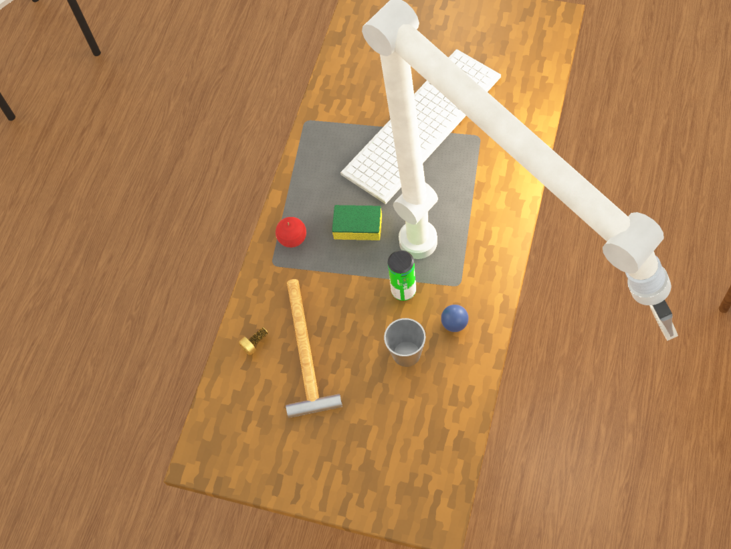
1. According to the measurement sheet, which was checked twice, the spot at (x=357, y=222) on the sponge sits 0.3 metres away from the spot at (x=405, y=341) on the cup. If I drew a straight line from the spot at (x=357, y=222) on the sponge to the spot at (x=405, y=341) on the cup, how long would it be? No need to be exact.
0.3 metres.
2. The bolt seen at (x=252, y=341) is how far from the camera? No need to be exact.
2.2 metres.
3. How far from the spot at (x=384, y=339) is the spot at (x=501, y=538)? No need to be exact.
1 metre.
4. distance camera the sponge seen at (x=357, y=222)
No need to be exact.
2.3 metres.
